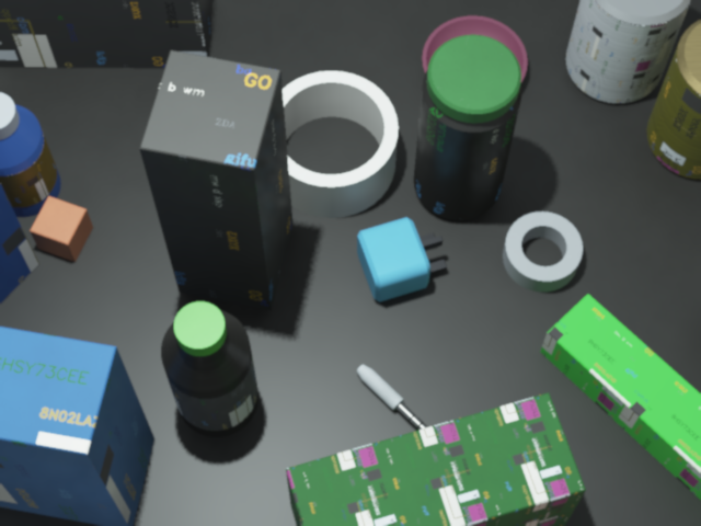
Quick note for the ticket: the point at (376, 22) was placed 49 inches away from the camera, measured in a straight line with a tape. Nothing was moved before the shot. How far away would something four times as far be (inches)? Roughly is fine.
196

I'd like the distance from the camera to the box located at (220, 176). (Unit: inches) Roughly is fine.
36

